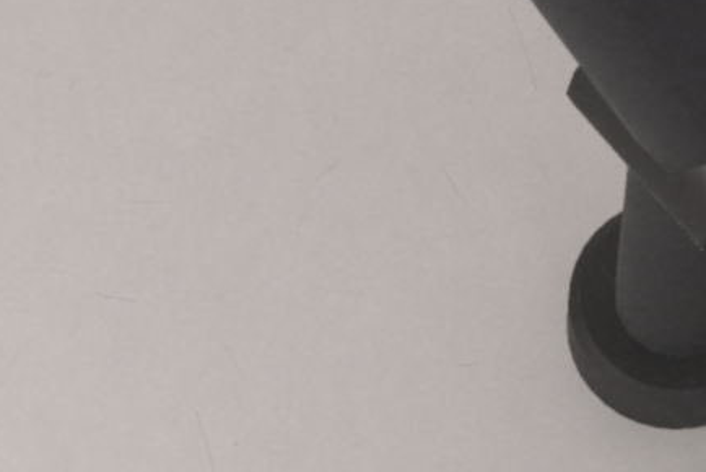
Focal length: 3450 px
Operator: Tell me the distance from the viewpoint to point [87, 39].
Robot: 1.213 m
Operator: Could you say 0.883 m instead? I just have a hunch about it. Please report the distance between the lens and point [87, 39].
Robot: 1.213 m
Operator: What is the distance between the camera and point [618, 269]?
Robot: 1.108 m
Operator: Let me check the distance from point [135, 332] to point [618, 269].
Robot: 0.174 m
